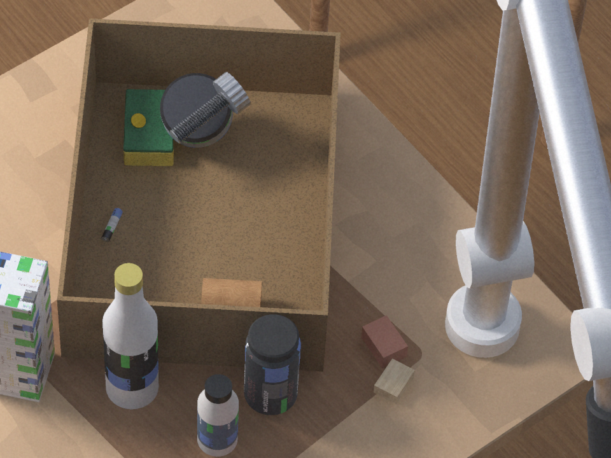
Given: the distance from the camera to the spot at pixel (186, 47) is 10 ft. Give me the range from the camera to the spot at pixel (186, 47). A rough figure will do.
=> 10 ft
